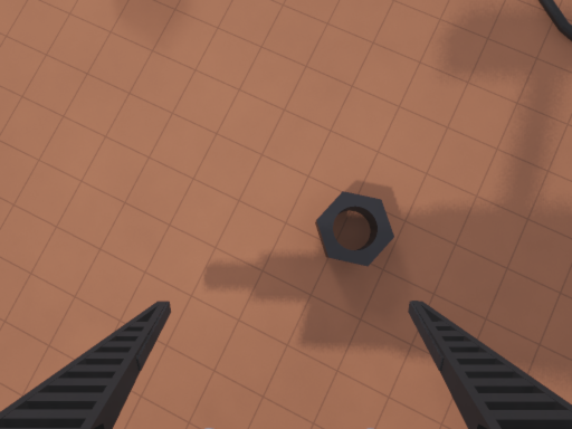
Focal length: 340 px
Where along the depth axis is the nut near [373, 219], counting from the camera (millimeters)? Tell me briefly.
It's roughly 163 mm from the lens.
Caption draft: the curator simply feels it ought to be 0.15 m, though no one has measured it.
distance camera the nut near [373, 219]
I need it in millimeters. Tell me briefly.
Maybe 163 mm.
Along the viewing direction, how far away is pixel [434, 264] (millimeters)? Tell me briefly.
Around 173 mm.
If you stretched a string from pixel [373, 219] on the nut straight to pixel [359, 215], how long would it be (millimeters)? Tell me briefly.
That's roughly 15 mm.
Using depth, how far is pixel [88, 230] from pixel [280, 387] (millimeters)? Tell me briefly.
Close to 129 mm.
